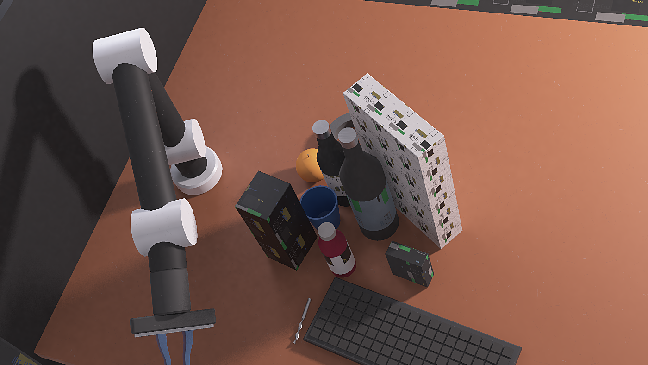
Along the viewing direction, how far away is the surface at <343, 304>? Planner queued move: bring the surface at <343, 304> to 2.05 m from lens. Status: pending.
1.53 m
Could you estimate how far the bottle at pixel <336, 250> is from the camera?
1.49 m
